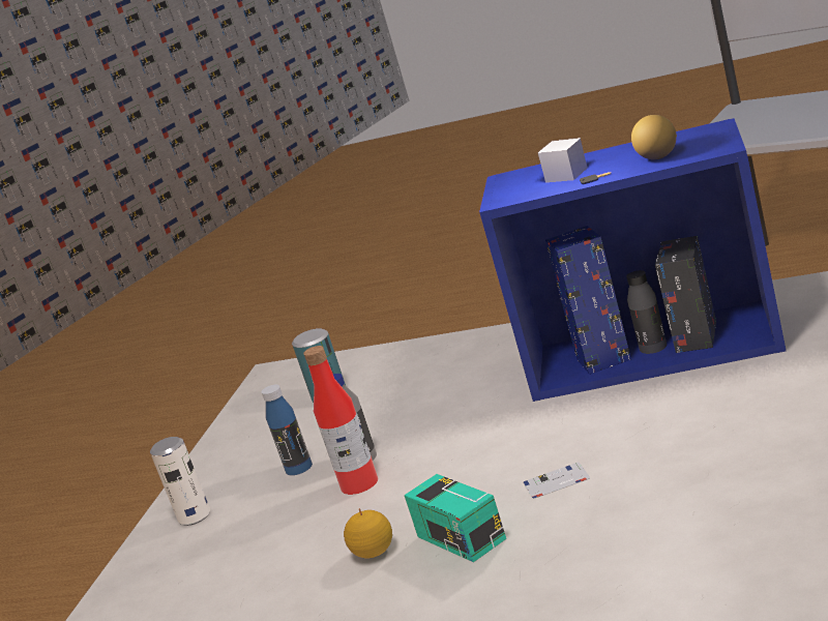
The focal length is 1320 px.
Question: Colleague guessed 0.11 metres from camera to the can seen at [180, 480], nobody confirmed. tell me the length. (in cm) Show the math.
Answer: Distance from the camera ≈ 202.8 cm
Edges: (163, 439), (197, 523)
Size in the image = √((197 - 163)² + (523 - 439)²) = 91 px
Actual size = distance from the camera × size in the image / focal length = 202.8 × 91 / 1320 = 14.0 cm
